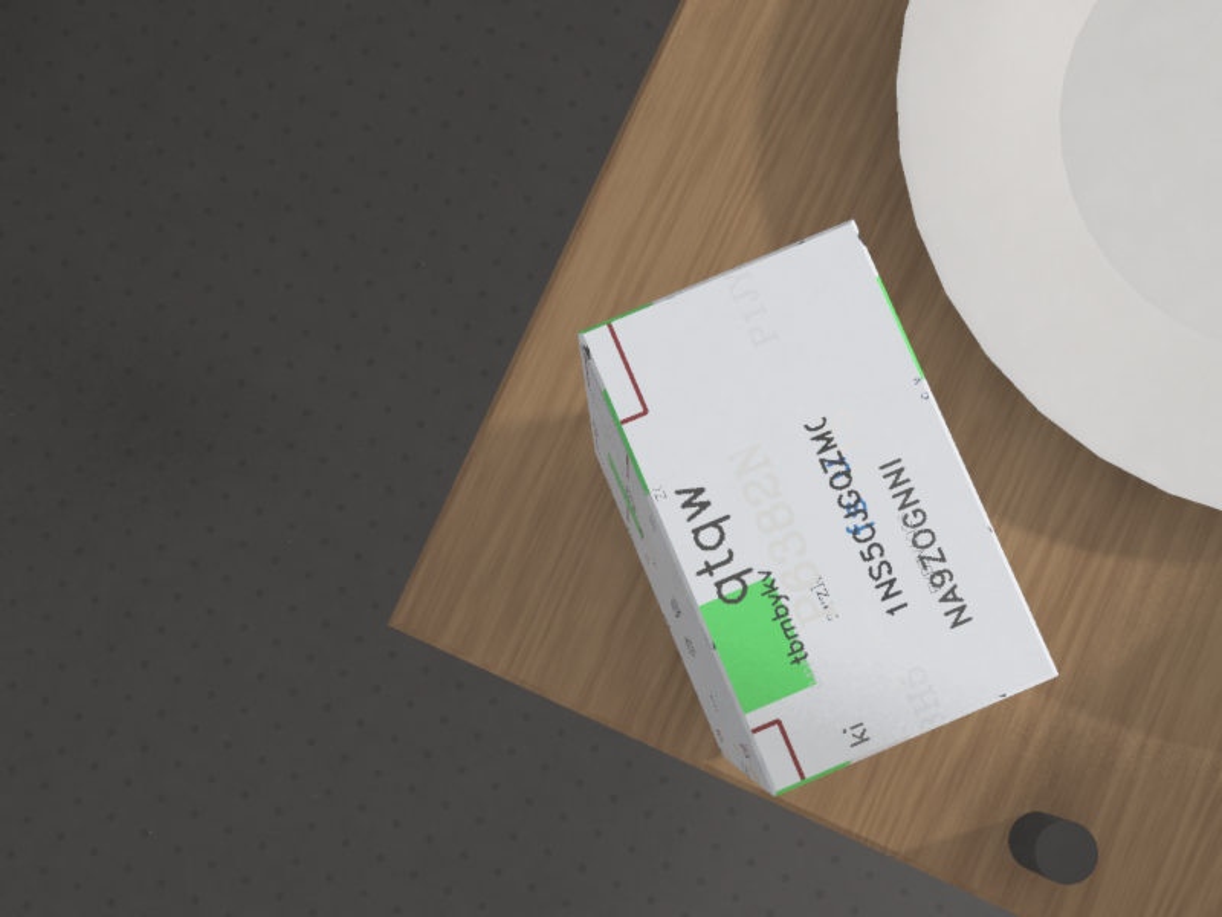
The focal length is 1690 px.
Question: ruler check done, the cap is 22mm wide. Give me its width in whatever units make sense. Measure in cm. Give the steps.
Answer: Actual size ≈ 2.2 cm (given)
Answer: 2.2 cm
